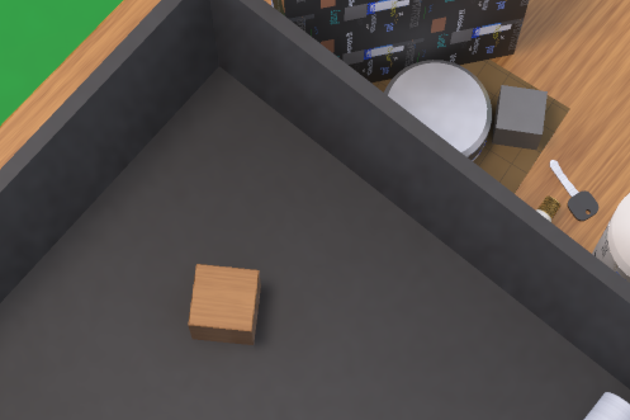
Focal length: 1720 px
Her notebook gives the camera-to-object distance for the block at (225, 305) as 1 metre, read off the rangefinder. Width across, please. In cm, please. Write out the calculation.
Depth = 100.0 cm (your figure)
Edge pixels: (191, 301), (257, 308)
Apparent size = √((257 - 191)² + (308 - 301)²) = 66 px
True size = depth · apparent size / focal length = 100.0 · 66 / 1720 = 3.8 cm
